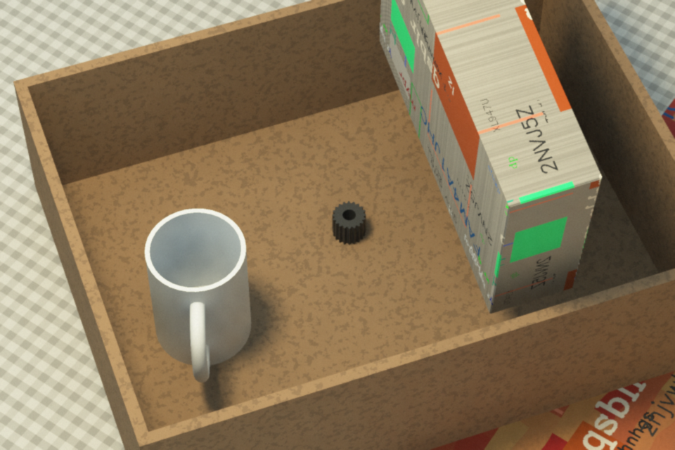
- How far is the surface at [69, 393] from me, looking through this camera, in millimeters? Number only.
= 1368
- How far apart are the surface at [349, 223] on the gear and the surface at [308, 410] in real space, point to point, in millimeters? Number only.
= 213
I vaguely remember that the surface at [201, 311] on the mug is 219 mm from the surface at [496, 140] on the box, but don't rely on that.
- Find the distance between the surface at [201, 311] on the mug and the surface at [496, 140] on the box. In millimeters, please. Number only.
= 240
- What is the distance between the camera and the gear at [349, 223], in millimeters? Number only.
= 1420
